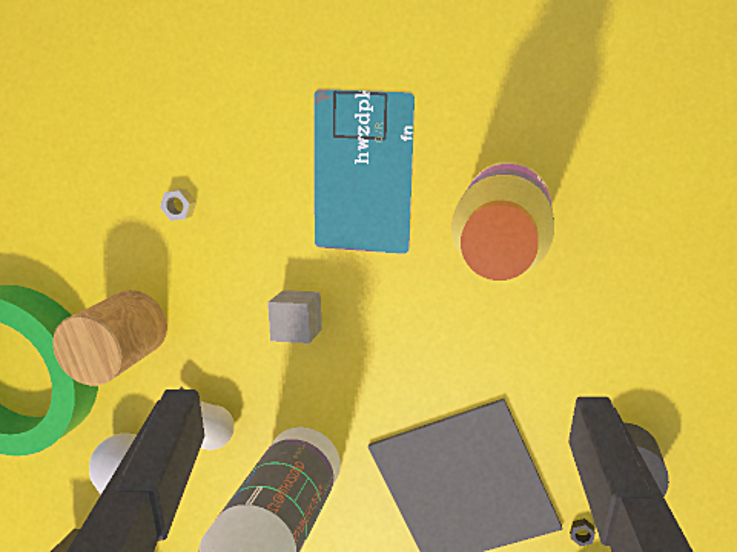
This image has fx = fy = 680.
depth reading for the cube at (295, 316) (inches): 15
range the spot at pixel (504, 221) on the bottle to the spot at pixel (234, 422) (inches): 9
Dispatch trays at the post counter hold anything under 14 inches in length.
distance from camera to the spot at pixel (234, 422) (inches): 17
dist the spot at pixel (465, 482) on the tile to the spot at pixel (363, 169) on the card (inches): 8
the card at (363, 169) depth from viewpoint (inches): 14
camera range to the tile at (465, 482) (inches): 16
